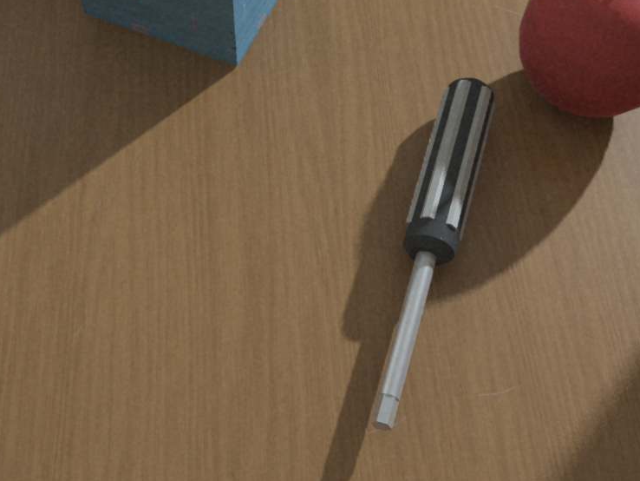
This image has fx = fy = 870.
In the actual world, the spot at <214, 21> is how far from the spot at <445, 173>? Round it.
About 11 centimetres, straight-line.
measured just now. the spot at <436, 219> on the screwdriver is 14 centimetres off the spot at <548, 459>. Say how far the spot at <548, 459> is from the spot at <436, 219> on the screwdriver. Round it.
According to the information above, 14 centimetres.
